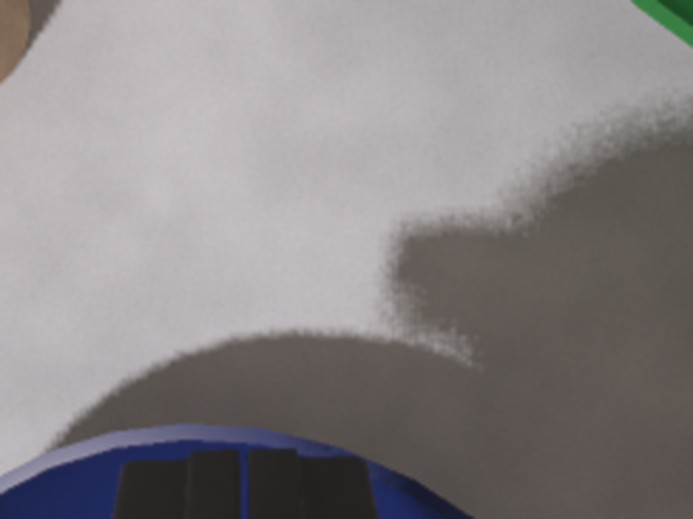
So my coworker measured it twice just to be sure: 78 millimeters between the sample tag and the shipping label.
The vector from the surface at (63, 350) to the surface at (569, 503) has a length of 125 millimeters.
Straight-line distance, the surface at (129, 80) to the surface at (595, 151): 113 millimeters.
